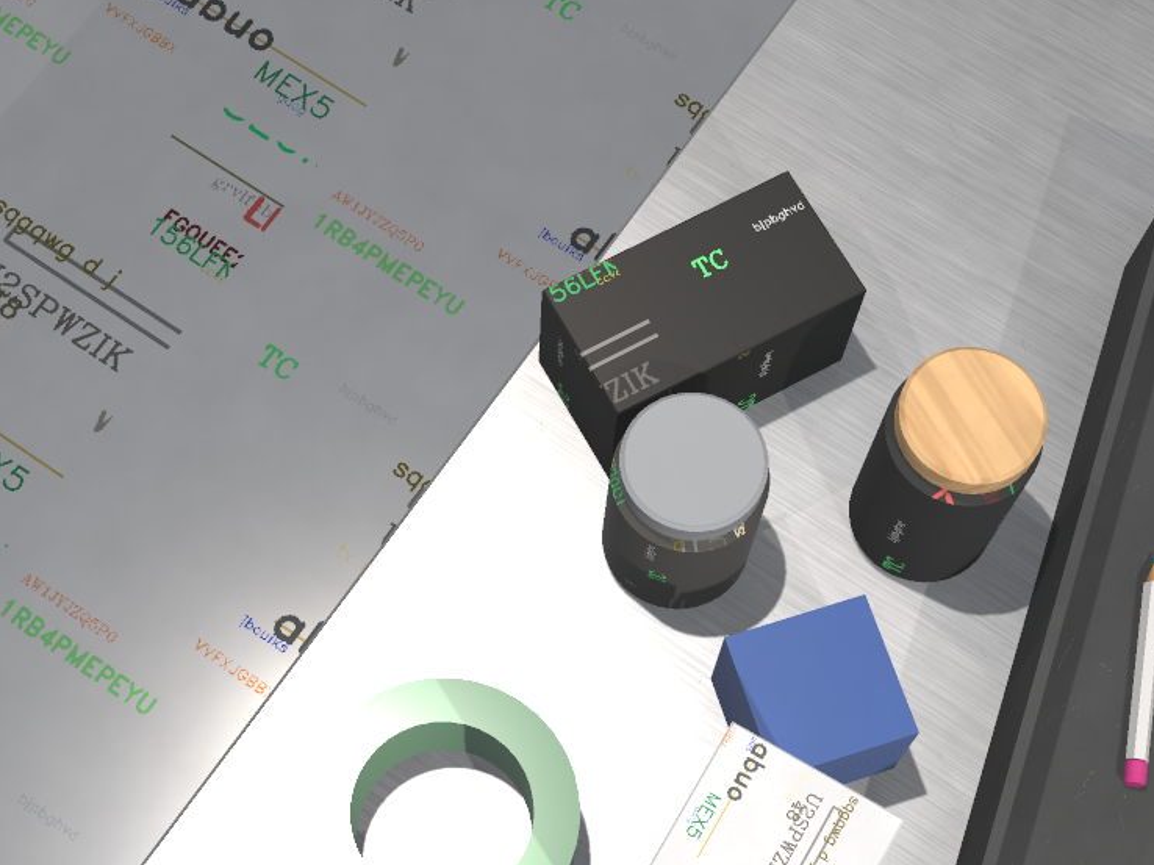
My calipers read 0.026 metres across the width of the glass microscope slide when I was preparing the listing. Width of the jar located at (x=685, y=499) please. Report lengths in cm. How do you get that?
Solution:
Distance ≈ 92.1 cm
Edge pixels: (610, 475), (757, 524)
Size in the image = √((757 - 610)² + (524 - 475)²) = 155 px
Focal length ≈ 2220 px
Real size = distance · size in the image / focal length = 92.1 · 155 / 2220 = 6.4 cm
